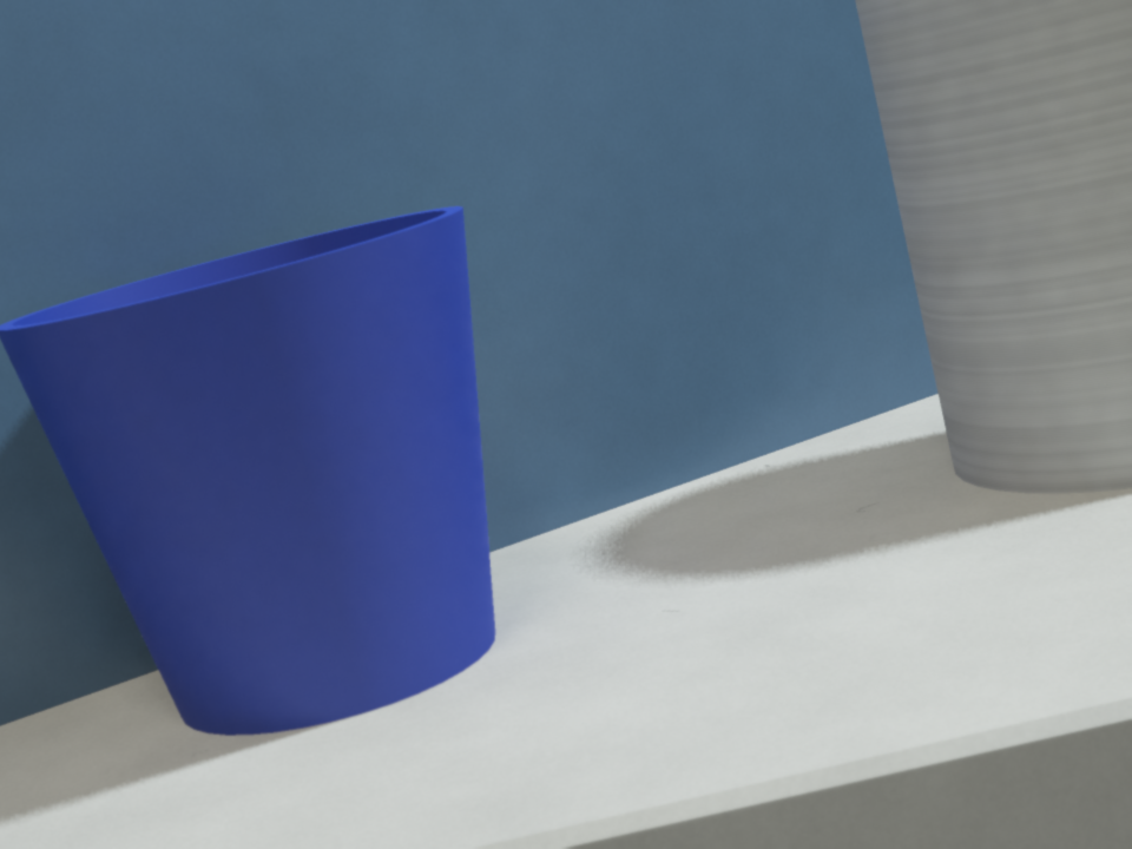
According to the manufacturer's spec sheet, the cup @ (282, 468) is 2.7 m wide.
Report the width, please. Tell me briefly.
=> It looks closer to 2.7 inches, so I'd double-check that 2.7 m.
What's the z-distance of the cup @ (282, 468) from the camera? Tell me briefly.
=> Its depth is about 11.9 inches.
